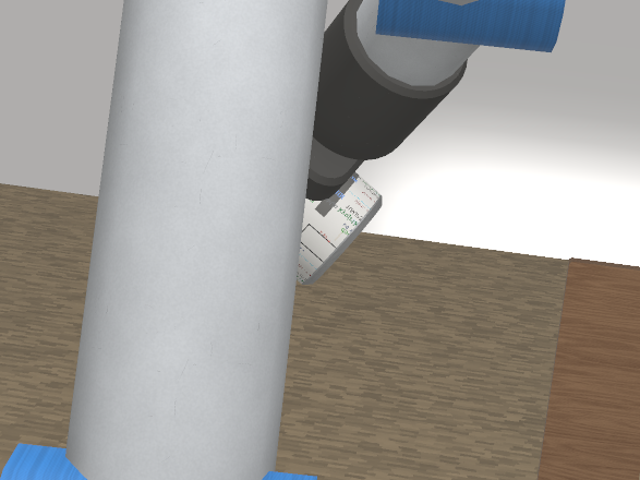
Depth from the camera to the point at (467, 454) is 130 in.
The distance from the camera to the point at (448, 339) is 159 in.
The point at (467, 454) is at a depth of 130 in.
